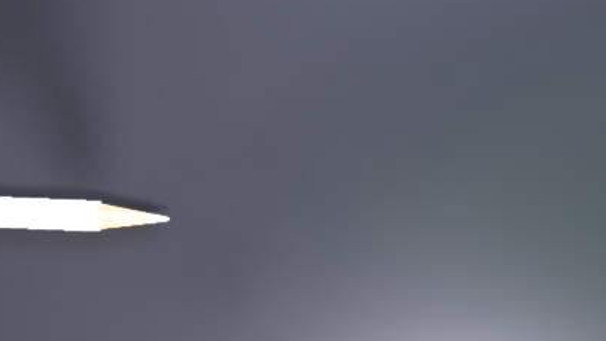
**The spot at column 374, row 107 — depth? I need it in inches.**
approx. 10 inches

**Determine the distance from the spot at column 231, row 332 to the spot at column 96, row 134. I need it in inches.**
approx. 3 inches

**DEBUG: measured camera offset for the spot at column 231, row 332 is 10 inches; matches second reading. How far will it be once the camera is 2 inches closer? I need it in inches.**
8 inches

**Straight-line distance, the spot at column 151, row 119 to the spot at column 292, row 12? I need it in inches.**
approx. 2 inches

